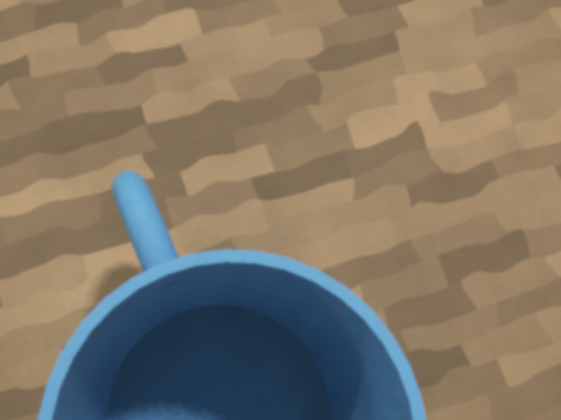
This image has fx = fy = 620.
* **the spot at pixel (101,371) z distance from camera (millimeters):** 182
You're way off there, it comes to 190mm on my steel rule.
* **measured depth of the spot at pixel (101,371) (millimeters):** 190
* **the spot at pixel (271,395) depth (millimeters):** 236
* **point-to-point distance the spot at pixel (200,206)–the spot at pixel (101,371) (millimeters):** 87
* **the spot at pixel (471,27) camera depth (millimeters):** 293
